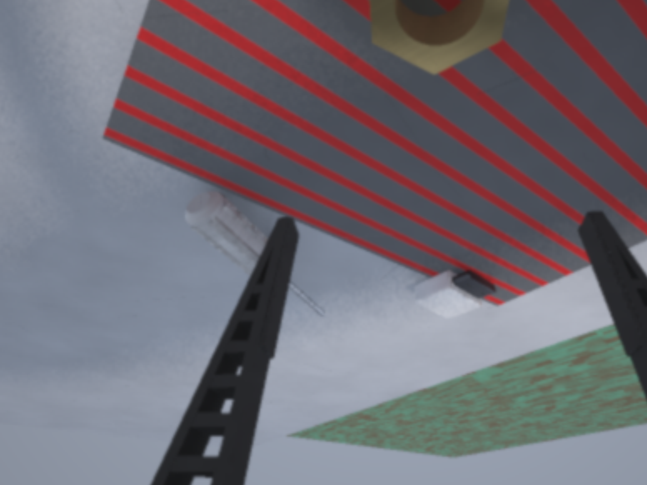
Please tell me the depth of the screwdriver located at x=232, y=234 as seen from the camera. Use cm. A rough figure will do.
Around 17 centimetres.
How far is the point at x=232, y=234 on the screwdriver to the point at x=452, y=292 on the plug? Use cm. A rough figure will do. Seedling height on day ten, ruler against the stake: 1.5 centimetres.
Around 11 centimetres.
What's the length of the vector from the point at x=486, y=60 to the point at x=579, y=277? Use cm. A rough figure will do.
Around 16 centimetres.
